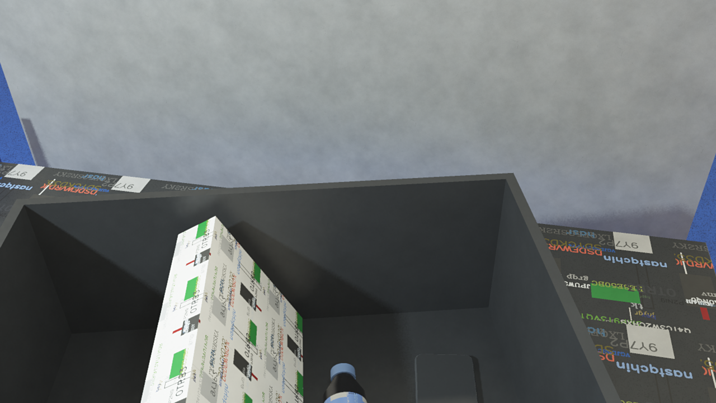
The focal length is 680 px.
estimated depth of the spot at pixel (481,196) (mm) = 845
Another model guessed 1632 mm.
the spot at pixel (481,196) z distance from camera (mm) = 845
